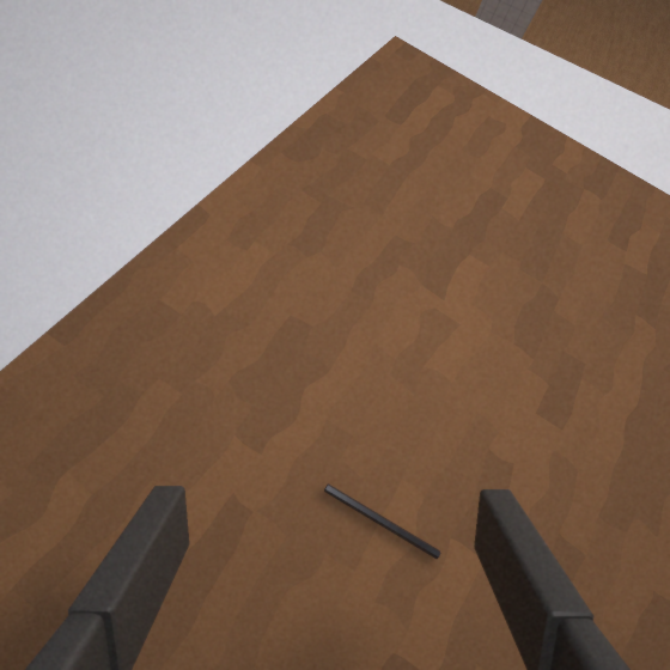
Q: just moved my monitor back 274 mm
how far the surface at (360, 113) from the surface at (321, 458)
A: 191 mm
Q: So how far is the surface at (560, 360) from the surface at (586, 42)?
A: 2125 mm
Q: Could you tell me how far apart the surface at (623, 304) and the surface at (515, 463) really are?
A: 109 mm
